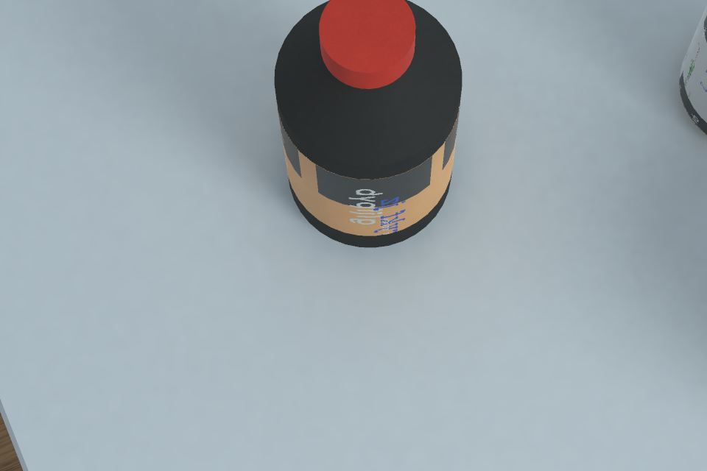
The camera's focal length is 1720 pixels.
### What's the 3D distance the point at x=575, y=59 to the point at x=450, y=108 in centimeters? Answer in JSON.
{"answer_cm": 12.1}

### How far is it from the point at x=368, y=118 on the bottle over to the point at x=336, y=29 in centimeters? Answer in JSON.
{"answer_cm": 3.3}

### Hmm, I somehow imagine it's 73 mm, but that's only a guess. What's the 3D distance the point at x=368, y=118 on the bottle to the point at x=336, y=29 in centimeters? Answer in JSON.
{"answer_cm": 3.3}

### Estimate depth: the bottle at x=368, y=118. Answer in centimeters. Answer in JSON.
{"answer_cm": 55.1}

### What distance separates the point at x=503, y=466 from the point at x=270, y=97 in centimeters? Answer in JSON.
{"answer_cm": 16.8}

